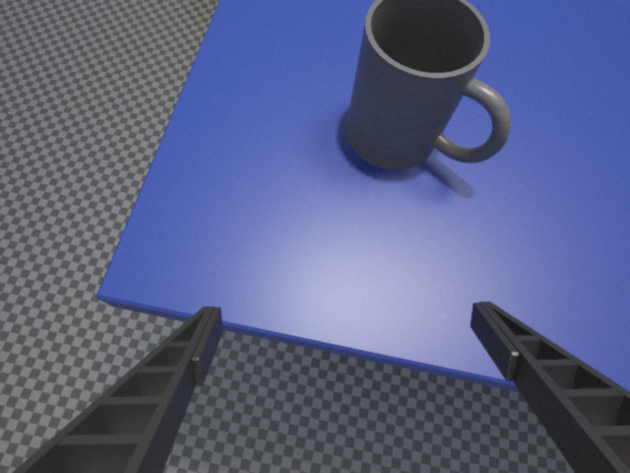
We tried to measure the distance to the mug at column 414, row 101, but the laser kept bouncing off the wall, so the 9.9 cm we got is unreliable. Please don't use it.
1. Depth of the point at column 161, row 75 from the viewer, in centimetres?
Roughly 133.6 centimetres.
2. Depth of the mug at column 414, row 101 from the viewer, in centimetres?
The camera is 22.4 centimetres from the mug at column 414, row 101.
